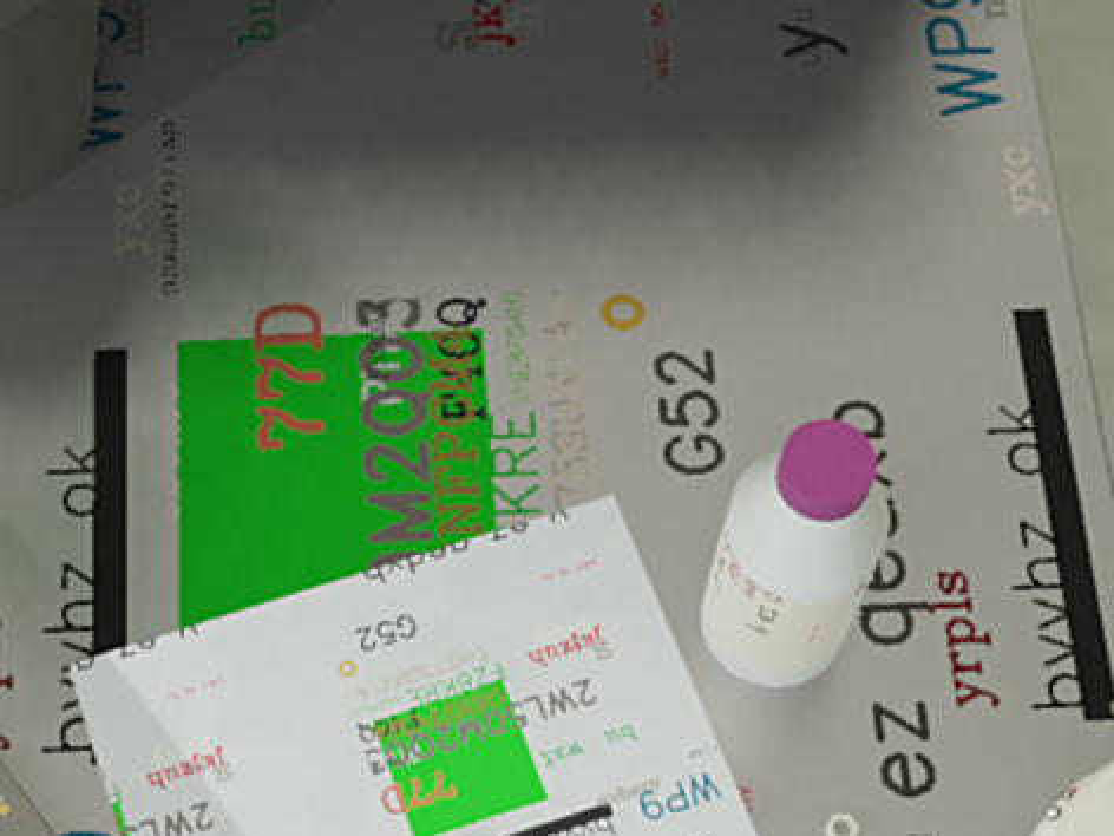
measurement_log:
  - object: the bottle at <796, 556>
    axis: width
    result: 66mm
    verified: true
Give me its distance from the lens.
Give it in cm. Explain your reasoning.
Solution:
Real size = 6.6 cm (from the question)
Edges: (724, 522), (869, 580)
Apparent size = √((869 - 724)² + (580 - 522)²) = 156 px
Focal length ≈ 2370 px
Depth = focal length · real size / apparent size = 2370 · 6.6 / 156 = 100.3 cm
